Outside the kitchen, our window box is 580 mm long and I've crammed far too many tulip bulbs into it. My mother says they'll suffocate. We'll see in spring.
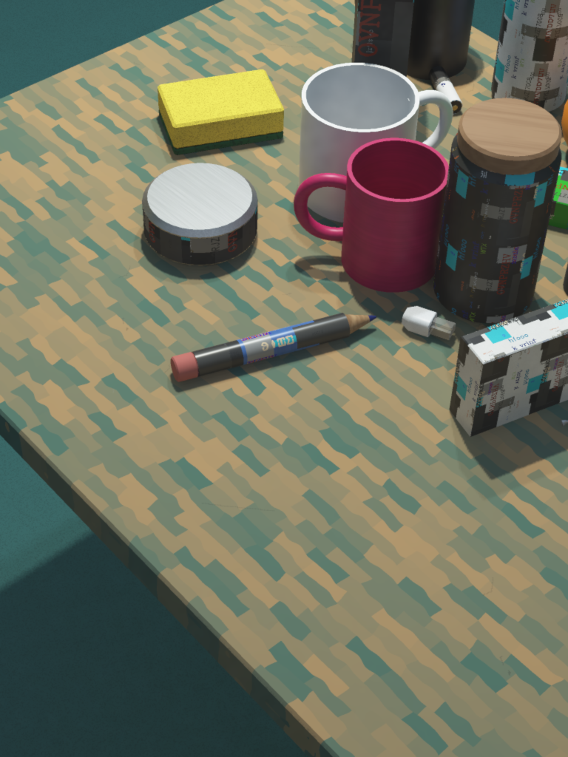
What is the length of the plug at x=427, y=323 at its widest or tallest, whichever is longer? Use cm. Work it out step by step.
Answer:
Distance ≈ 98.4 cm
Endpoints: (403, 315), (452, 331)
Apparent span = √((452 − 403)² + (331 − 315)²) = 52 px
Focal length ≈ 1410 px
Real span = distance × apparent span / focal length = 98.4 × 52 / 1410 = 3.6 cm
